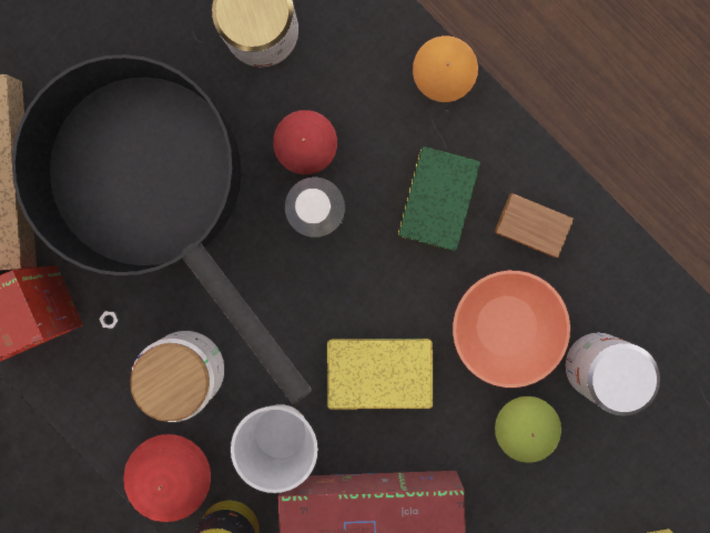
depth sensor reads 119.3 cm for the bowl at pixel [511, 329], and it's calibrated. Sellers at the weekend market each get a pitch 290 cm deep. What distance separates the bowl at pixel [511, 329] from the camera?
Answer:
119.3 cm
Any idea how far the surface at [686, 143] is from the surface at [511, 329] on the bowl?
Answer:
106 cm
